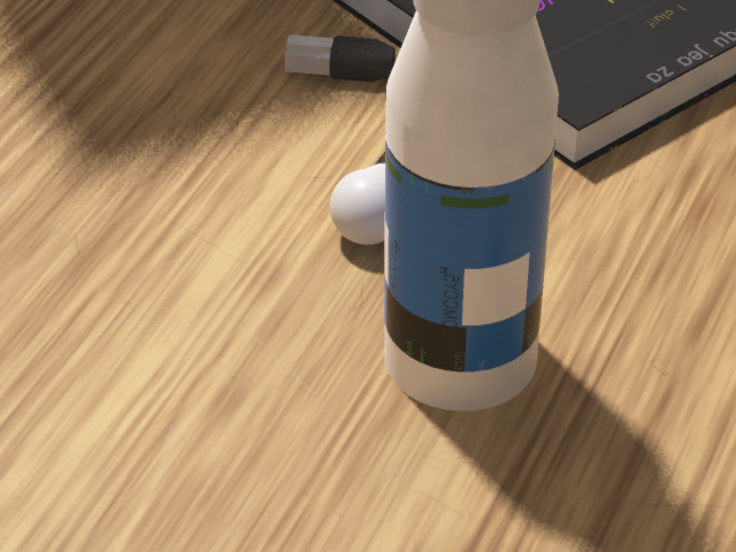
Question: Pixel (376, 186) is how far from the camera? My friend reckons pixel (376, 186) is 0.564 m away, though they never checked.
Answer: 0.551 m

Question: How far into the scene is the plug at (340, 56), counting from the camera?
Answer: 0.617 m

